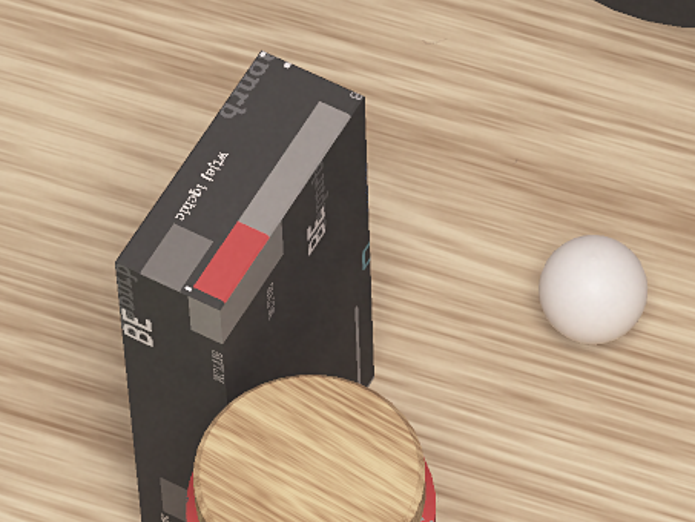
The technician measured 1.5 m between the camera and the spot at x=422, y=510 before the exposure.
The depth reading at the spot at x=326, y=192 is 1.5 m.
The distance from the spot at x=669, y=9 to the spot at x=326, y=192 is 0.2 m.
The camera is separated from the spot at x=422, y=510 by 1.5 m.
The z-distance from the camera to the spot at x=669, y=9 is 1.7 m.
